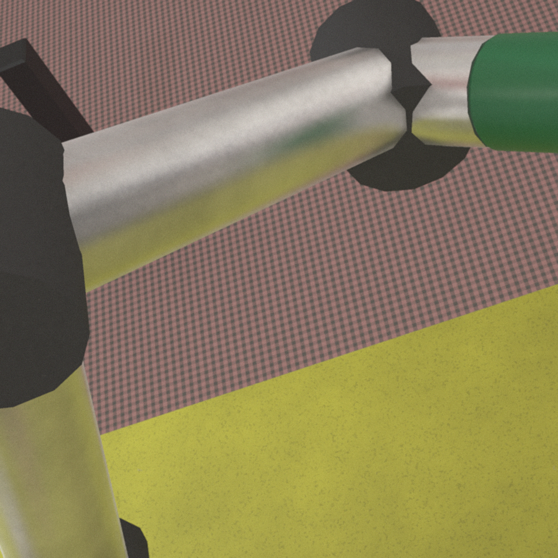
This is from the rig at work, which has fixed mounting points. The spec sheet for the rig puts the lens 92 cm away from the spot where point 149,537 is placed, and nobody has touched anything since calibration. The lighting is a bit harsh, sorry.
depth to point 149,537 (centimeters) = 92
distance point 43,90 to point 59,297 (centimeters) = 166.9
